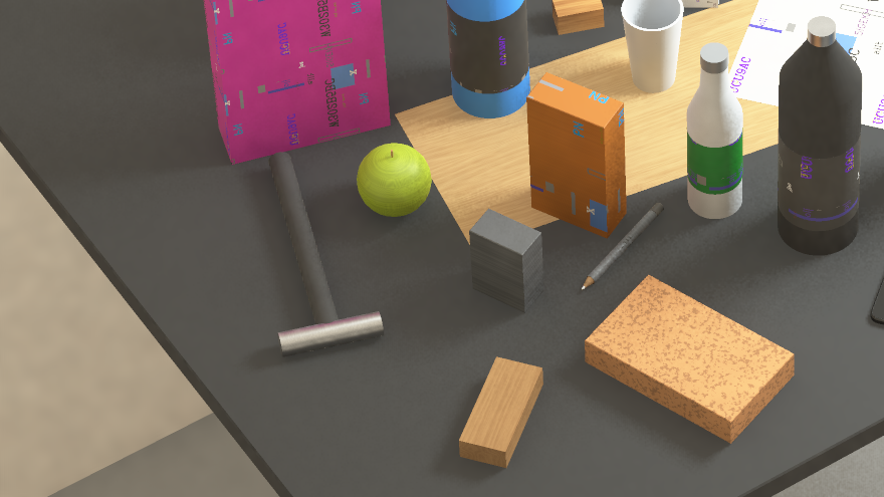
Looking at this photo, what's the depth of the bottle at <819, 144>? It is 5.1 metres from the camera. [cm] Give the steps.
Depth = 510.0 cm (as stated)
No estimate is needed, so the answer is 510.0 cm.
